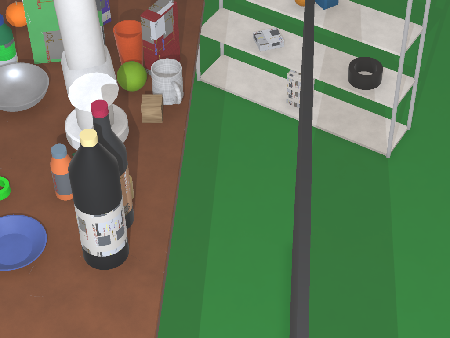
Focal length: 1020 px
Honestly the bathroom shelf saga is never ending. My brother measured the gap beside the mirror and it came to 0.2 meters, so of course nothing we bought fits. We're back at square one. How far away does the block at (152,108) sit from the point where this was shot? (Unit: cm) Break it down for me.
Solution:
Physical size ~ 4.7 cm
Endpoints: (141, 108), (163, 108)
Size in the image = 163 - 141 = 22 px
Depth = focal length * physical size / size in the image = 1020 * 4.7 / 22 = 217.9 cm
